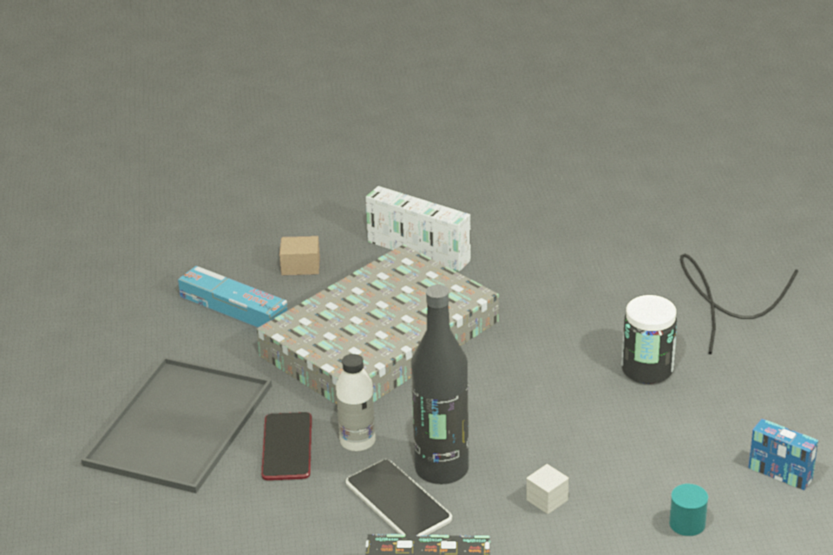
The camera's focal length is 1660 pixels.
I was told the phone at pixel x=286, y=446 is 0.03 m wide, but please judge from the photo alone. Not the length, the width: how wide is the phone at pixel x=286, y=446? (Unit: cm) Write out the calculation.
Depth ≈ 236.5 cm
Opposite edges: (263, 445), (310, 446)
Size in pixels = √((310 − 263)² + (446 − 445)²) = 47 px
Physical size = depth × size in pixels ÷ focal length = 236.5 × 47 ÷ 1660 = 6.7 cm
